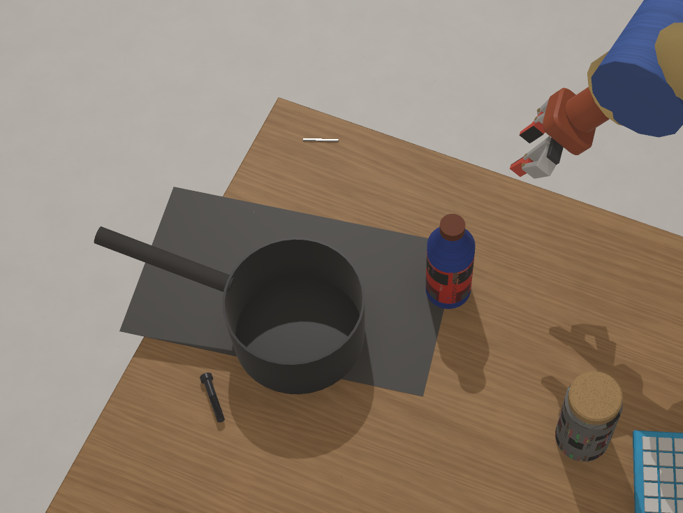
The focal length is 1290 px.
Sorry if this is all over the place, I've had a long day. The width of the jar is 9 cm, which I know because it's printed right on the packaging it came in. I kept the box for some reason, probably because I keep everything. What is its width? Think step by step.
True span ≈ 9.0 cm (given)
No estimate is needed, so the answer is 9.0 cm.
